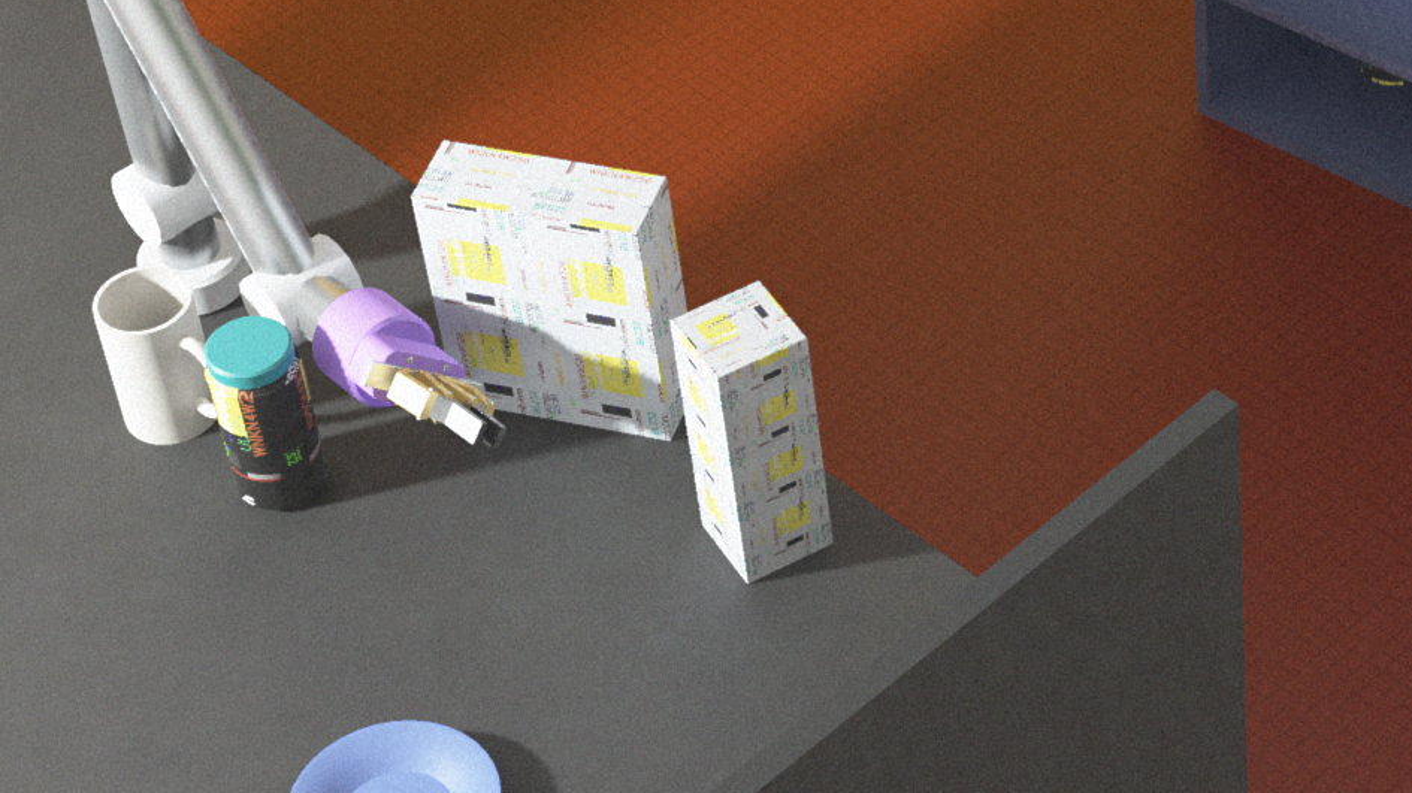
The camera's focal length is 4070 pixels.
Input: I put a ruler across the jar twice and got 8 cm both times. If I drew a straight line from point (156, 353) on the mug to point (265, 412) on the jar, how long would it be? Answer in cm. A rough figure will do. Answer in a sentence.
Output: It comes to 15 cm.
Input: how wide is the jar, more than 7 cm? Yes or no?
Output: yes
